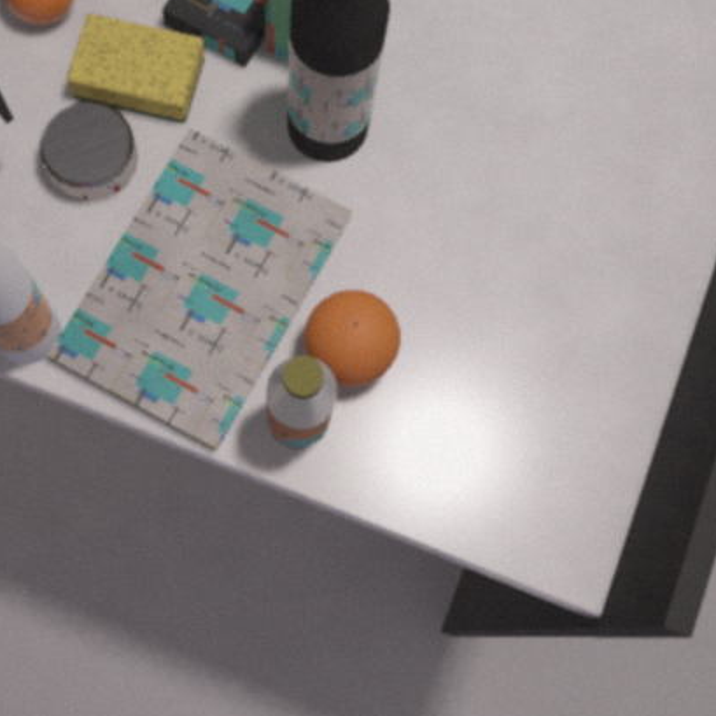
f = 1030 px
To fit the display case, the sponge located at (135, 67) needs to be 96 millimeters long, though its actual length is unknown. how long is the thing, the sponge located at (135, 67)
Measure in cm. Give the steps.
Distance from the camera ≈ 93.9 cm
Edge pixels: (74, 53), (196, 82)
Size in the image = √((196 - 74)² + (82 - 53)²) = 125 px
Actual size = distance from the camera · size in the image / focal length = 93.9 · 125 / 1030 = 11.4 cm
